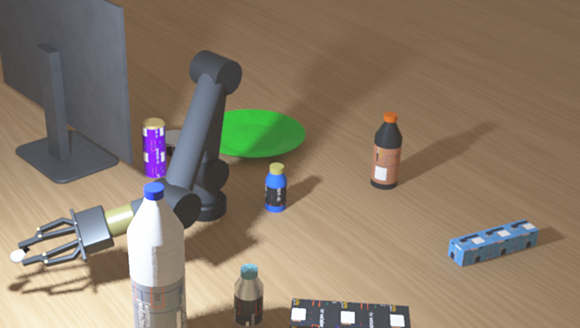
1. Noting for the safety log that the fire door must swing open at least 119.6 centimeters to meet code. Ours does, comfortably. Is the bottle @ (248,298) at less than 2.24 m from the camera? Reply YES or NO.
YES
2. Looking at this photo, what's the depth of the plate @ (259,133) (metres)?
~2.13 m
